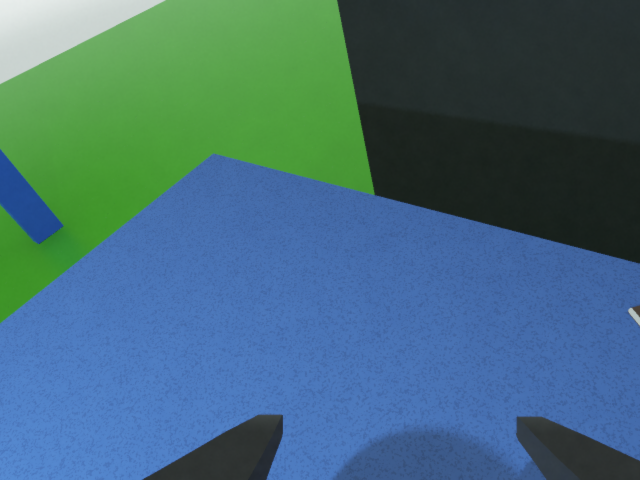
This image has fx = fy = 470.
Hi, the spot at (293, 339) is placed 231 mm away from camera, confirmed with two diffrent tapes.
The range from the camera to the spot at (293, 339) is 231 mm.
